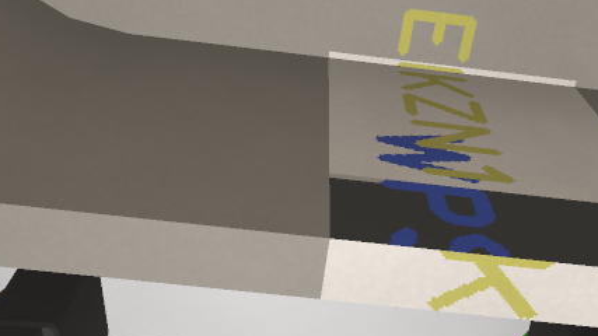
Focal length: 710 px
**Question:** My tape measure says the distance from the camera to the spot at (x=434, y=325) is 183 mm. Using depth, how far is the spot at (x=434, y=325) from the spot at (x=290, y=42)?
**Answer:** 85 mm

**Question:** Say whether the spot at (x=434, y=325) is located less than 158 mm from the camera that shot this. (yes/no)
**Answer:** no

